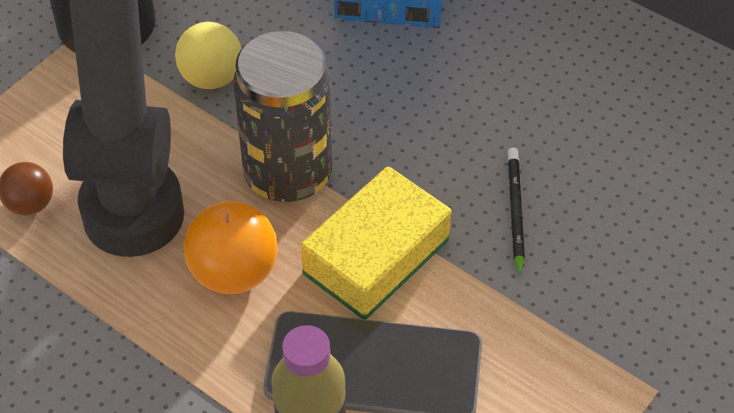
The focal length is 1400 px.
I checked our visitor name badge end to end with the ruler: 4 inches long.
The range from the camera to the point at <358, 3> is 48.9 inches.
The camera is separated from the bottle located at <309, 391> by 35.4 inches.
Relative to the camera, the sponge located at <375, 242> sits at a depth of 41.9 inches.
